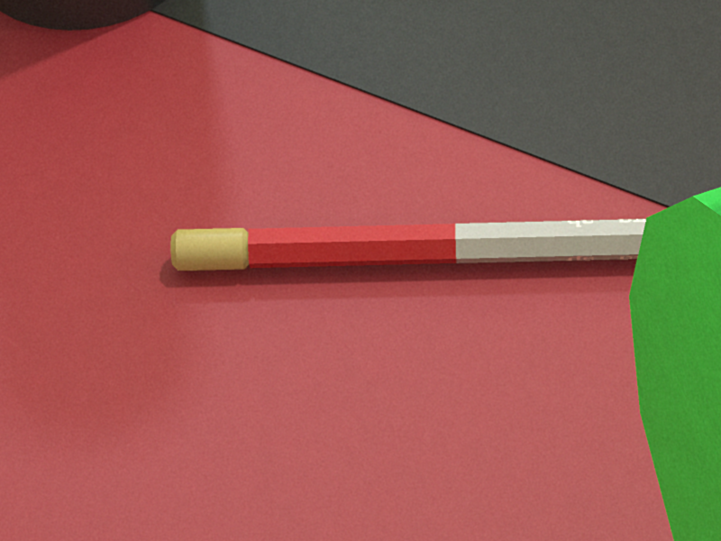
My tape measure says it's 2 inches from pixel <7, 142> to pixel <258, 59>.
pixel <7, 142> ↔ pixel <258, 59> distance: 2 inches.
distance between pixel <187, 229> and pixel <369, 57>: 2 inches.
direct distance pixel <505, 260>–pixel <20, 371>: 3 inches.
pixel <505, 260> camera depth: 20 inches.
